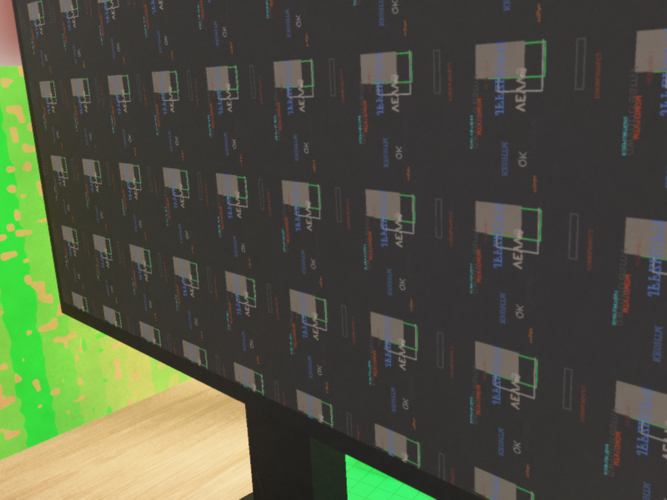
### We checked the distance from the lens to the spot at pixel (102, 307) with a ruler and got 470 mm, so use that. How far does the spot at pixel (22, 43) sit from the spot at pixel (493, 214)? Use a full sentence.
From the spot at pixel (493, 214) to the spot at pixel (22, 43) it is 395 mm.

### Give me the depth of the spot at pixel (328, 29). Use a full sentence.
Seen from the camera, the spot at pixel (328, 29) lies at a depth of 261 mm.

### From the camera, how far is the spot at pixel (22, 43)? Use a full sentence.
The scene depth at the spot at pixel (22, 43) is 476 mm.

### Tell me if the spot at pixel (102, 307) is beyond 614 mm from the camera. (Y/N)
N

